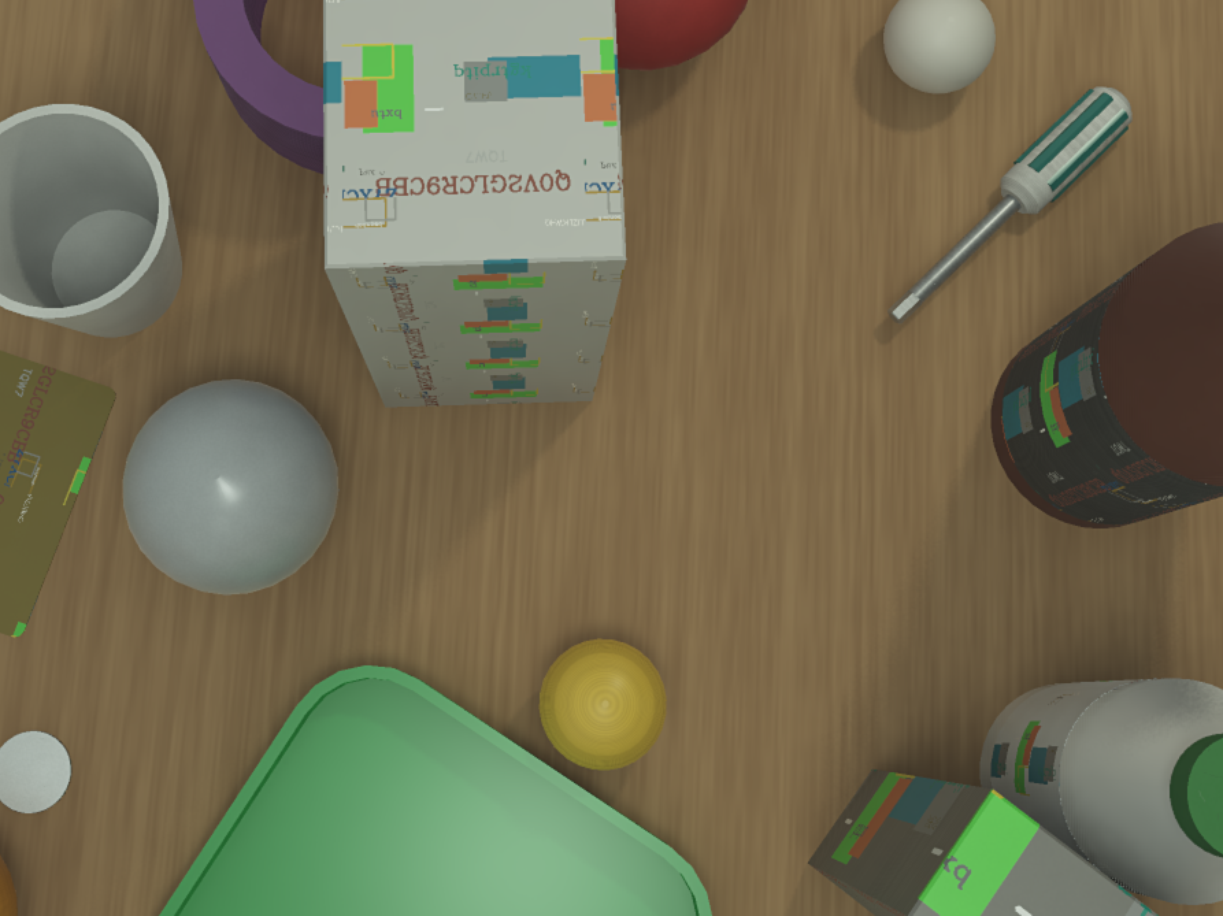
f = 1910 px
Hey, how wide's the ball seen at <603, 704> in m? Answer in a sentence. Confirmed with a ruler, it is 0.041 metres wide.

It's 0.041 metres, as stated.

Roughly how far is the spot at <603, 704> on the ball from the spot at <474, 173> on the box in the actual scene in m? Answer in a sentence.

I get 0.223 metres.

